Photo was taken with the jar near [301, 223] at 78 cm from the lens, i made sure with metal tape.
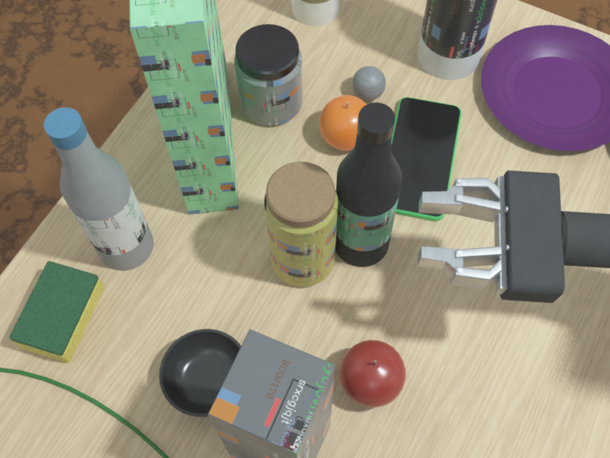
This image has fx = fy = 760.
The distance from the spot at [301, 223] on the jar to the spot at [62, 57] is 161.4 cm.
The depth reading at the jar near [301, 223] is 78 cm.
